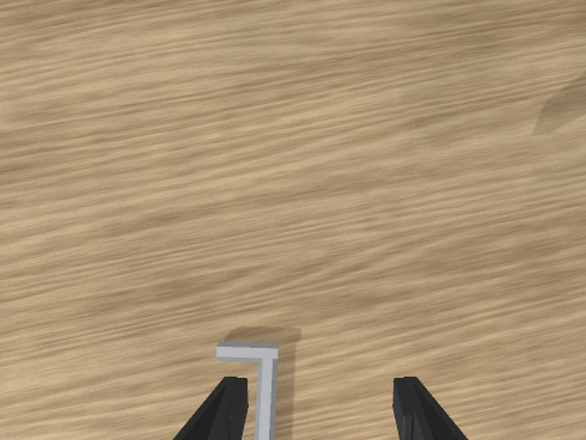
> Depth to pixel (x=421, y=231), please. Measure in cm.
21.3 centimeters
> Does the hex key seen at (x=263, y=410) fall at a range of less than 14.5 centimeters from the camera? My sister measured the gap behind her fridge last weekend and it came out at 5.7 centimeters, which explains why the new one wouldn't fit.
no
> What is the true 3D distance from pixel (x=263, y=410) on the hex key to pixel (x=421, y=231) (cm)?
9.4 centimeters
